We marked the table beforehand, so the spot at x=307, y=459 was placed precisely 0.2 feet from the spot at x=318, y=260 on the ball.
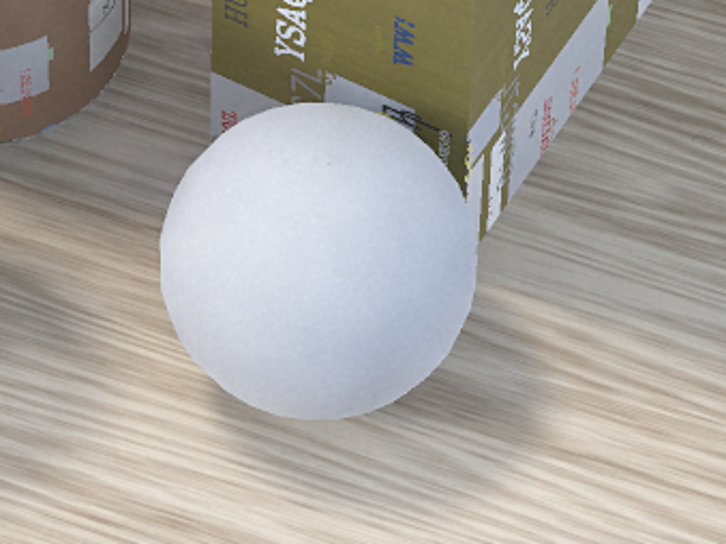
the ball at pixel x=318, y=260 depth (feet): 4
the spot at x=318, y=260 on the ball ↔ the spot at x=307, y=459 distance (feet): 0.2
